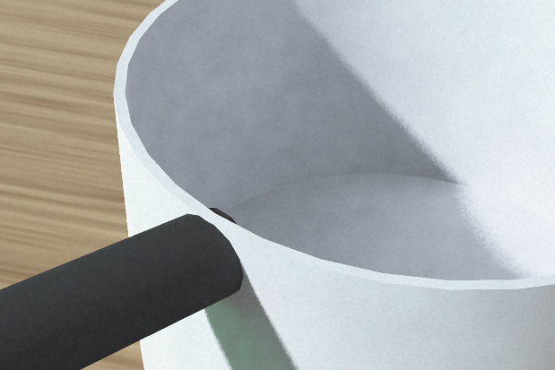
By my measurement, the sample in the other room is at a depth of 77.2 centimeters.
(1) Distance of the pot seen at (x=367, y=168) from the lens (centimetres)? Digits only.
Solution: 43.2
